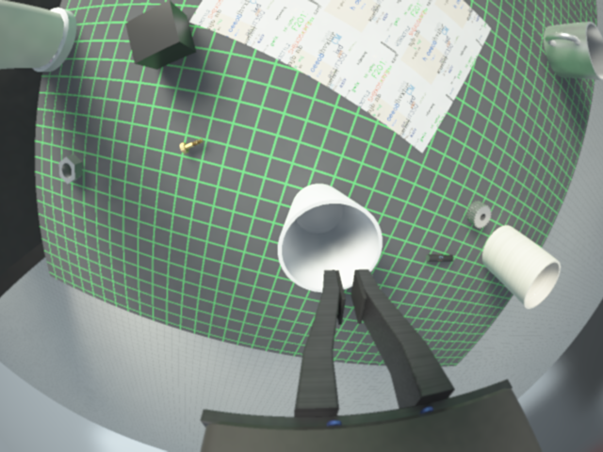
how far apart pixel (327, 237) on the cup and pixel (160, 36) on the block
10.6 inches
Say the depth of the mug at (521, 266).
10.1 inches
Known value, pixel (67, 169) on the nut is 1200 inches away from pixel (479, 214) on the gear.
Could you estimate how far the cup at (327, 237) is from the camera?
11.6 inches
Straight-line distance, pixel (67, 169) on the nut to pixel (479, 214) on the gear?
Roughly 21.6 inches. The 1200 inches figure must have the wrong number or unit.
